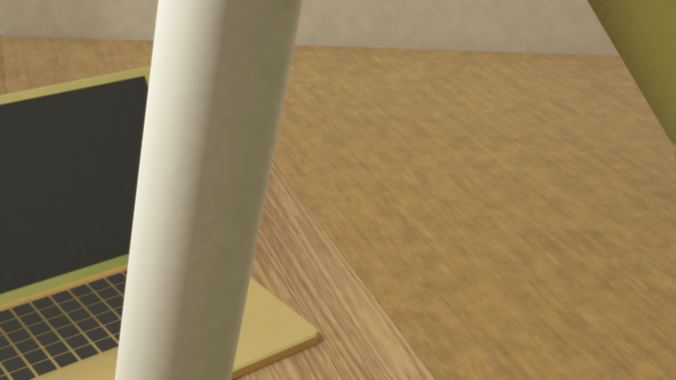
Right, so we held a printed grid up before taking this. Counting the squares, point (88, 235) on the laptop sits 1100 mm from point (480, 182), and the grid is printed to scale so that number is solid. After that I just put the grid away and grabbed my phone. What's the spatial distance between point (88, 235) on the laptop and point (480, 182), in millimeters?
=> 1100 mm.
